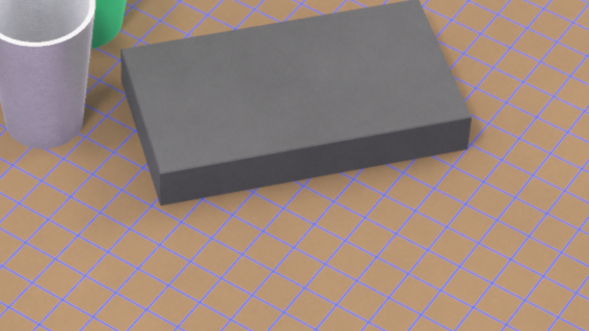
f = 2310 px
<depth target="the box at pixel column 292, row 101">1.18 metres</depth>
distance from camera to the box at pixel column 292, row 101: 1.18 metres
